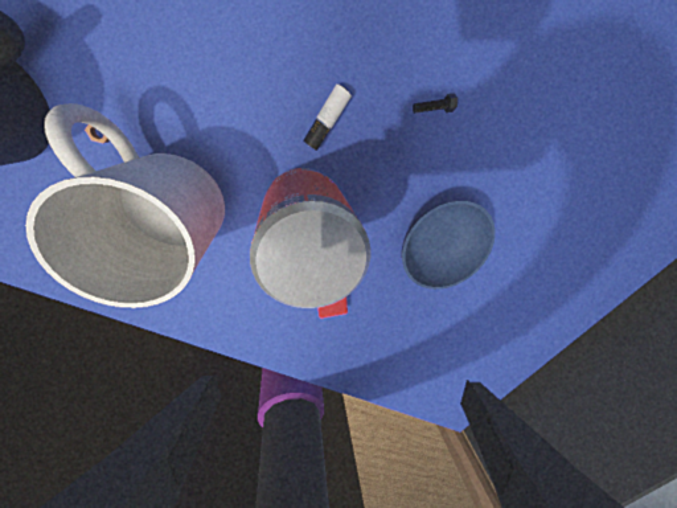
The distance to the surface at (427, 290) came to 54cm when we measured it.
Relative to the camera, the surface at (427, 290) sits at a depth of 54cm.
